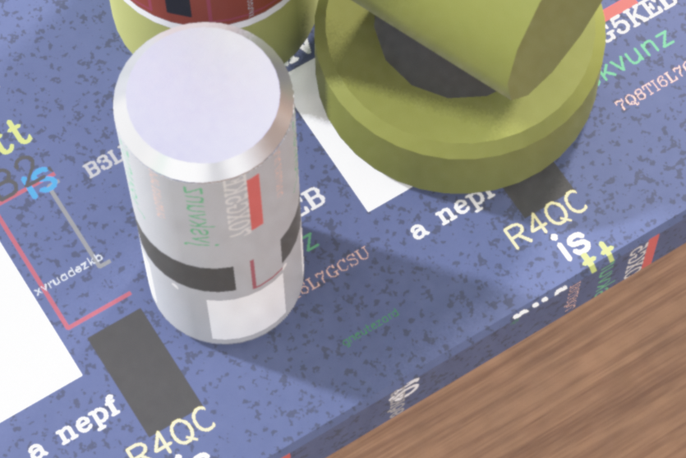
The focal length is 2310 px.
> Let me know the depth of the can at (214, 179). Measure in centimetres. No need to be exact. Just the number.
67
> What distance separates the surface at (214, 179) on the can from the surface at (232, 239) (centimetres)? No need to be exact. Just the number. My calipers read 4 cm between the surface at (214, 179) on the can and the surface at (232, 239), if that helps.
4
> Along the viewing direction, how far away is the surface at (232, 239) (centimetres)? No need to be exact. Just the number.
66
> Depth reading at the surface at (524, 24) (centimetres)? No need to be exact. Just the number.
66
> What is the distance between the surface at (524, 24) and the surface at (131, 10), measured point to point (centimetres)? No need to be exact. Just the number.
15
